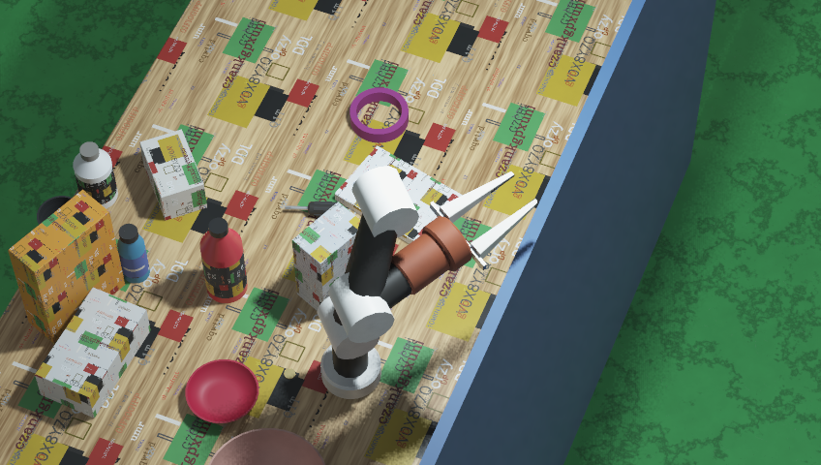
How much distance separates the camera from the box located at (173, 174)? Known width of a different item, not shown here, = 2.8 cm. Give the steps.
True size ≈ 13.6 cm
Endpoints: (158, 135), (188, 212)
Size in pixels = √((188 − 158)² + (212 − 135)²) = 83 px
Focal length ≈ 2240 px
Distance = focal length × true size ÷ size in pixels = 2240 × 13.6 ÷ 83 = 367.0 cm
